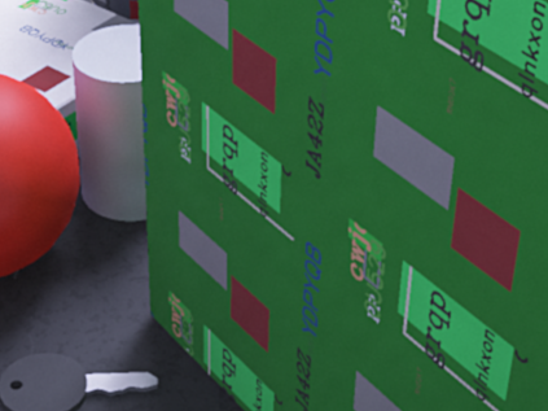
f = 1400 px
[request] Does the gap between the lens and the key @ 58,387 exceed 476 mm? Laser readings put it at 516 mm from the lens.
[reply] Yes.
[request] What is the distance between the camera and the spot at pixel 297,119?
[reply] 413 mm.
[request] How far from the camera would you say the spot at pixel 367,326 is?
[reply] 423 mm.
